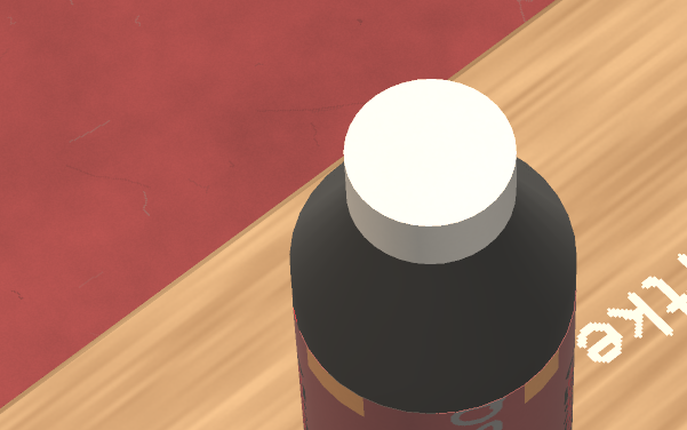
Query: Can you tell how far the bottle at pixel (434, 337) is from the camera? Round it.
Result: 73 cm.
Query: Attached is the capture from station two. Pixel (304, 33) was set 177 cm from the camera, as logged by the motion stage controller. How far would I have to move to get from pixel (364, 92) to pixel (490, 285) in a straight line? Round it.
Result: 103 cm.
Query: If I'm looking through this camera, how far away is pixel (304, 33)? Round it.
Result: 177 cm.
